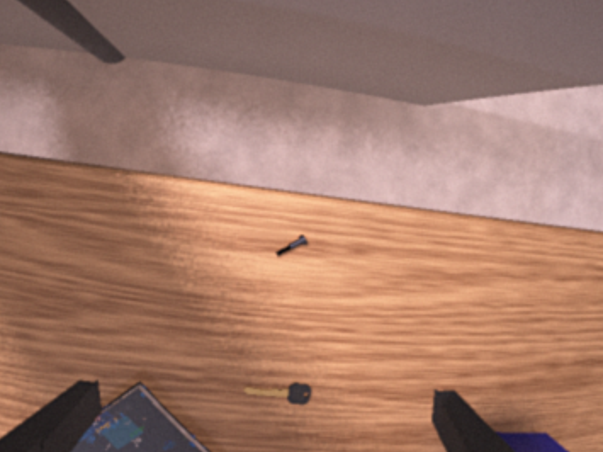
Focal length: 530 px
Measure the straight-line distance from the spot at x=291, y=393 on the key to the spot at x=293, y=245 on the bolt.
11.8 cm
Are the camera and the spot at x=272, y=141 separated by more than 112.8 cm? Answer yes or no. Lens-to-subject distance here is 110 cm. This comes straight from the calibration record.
No
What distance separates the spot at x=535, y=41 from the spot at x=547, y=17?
8.2 cm
